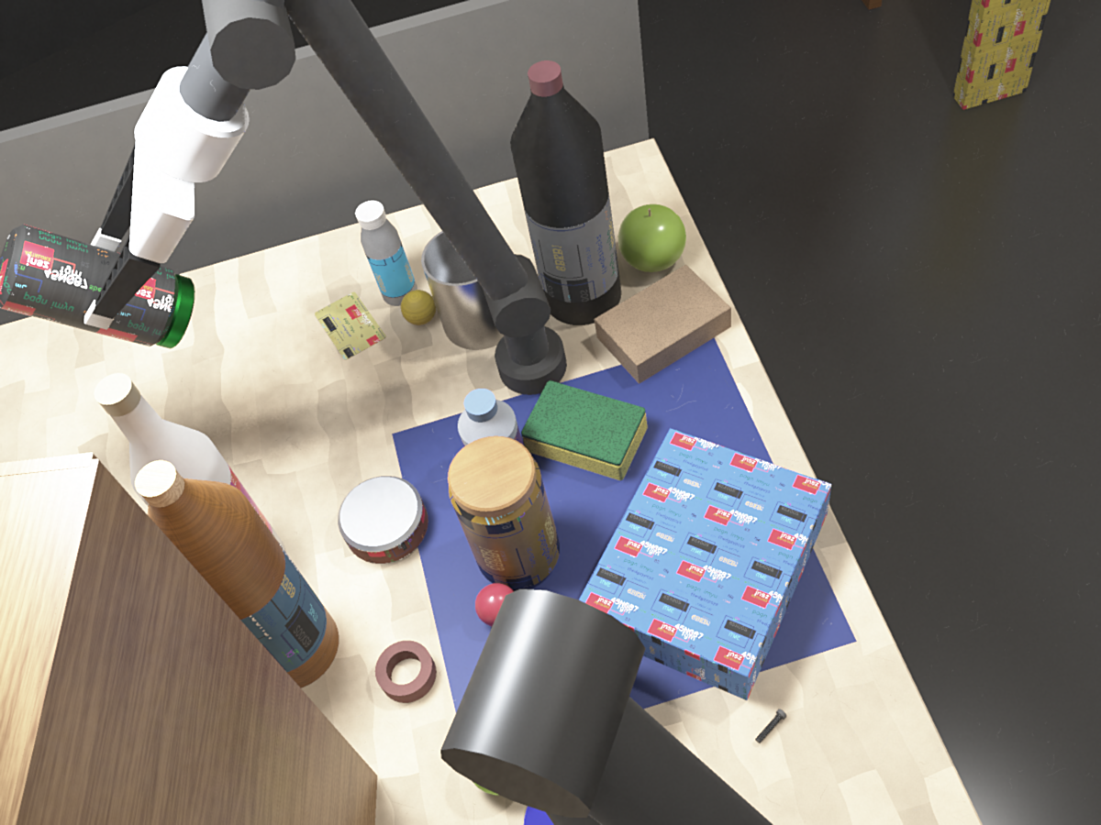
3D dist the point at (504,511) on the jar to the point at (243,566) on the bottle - 0.22 m
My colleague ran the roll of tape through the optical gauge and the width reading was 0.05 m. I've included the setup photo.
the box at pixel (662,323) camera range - 1.14 m
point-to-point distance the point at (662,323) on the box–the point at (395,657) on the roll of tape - 0.42 m
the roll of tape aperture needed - 0.05 m
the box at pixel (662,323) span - 0.12 m
